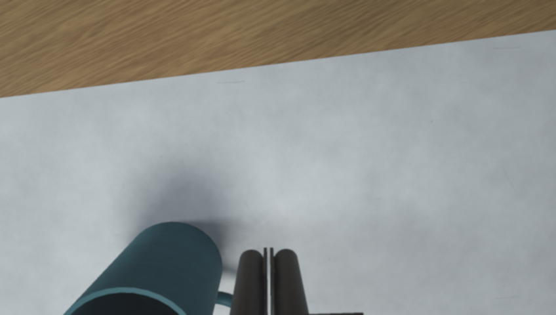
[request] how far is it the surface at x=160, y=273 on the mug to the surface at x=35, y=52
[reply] Approx. 0.194 m
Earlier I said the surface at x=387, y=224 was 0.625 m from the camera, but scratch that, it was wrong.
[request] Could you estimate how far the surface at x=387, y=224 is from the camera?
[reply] Approx. 0.277 m
